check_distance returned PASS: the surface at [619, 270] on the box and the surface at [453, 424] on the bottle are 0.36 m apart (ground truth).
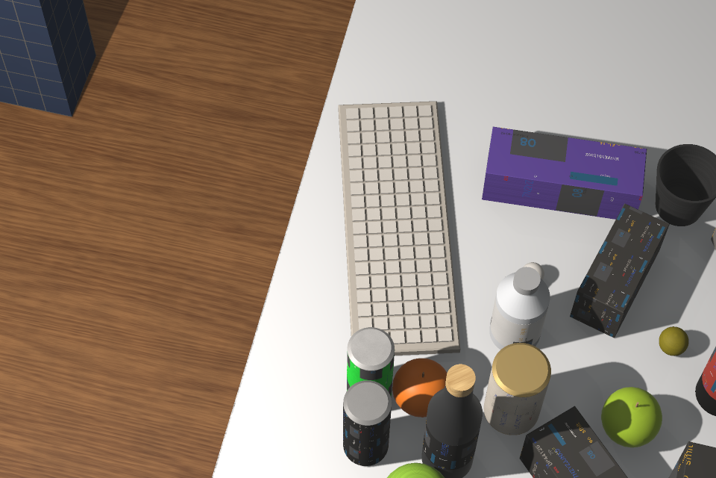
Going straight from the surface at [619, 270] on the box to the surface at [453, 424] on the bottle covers 0.36 m.
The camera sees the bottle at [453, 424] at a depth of 1.8 m.
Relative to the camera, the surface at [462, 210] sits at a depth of 2.14 m.
